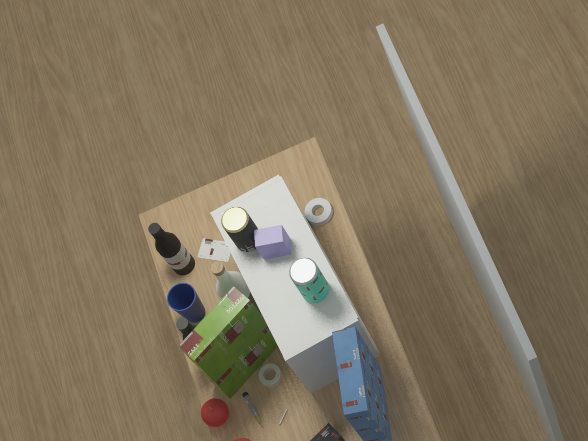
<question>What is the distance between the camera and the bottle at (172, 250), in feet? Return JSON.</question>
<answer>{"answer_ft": 12}</answer>
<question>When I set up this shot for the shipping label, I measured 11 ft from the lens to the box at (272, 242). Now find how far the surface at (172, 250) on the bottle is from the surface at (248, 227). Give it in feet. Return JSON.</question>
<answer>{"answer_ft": 1.1}</answer>
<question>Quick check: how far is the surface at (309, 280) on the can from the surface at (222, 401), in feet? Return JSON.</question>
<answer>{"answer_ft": 1.5}</answer>
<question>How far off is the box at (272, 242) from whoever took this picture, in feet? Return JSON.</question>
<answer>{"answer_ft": 11}</answer>
